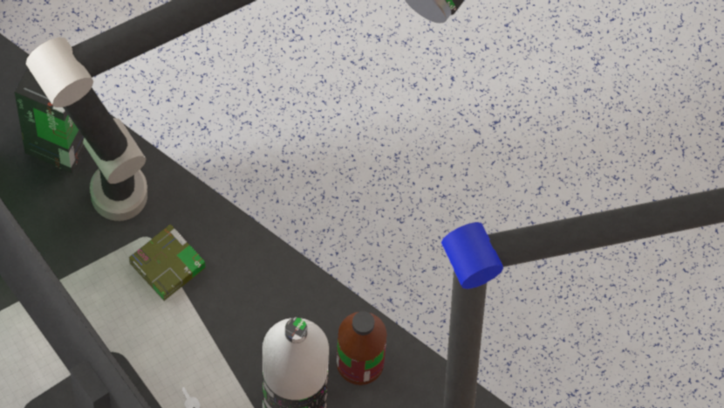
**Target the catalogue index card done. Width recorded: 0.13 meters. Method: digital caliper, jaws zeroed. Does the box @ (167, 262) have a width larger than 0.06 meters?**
Yep.

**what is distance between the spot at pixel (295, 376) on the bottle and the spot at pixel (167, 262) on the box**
Straight line: 0.37 meters.

